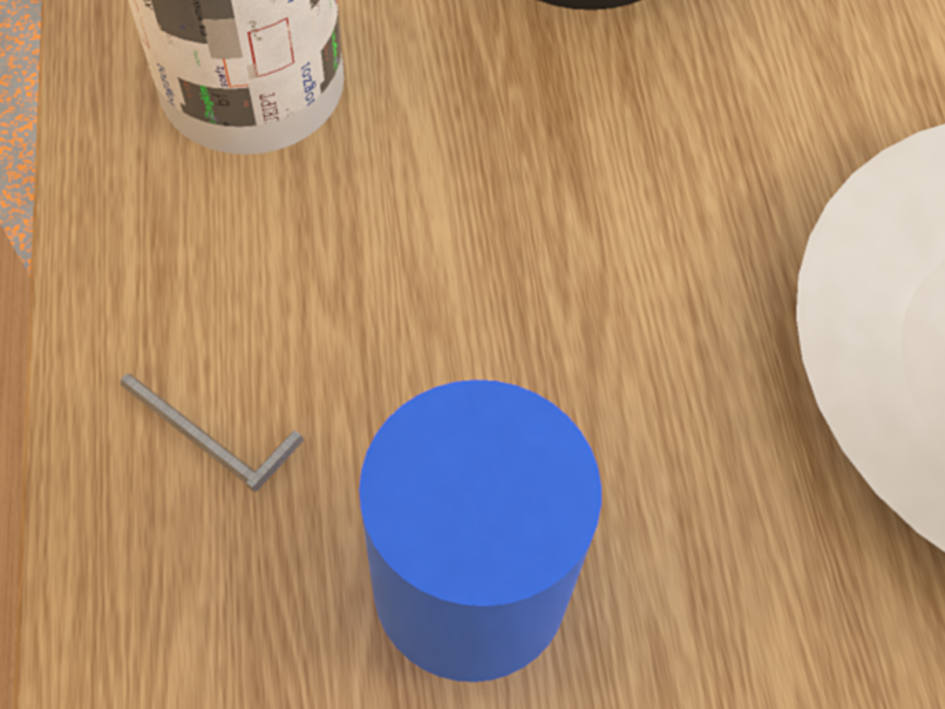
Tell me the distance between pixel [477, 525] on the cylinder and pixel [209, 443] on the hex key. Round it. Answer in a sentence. The segment joining pixel [477, 525] on the cylinder and pixel [209, 443] on the hex key has a length of 5 in.
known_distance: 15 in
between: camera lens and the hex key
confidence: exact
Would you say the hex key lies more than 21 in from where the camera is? No
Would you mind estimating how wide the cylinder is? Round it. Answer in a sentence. The true width of the cylinder is 2 in.
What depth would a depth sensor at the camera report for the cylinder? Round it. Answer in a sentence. The distance from the camera to the cylinder is 11 in.
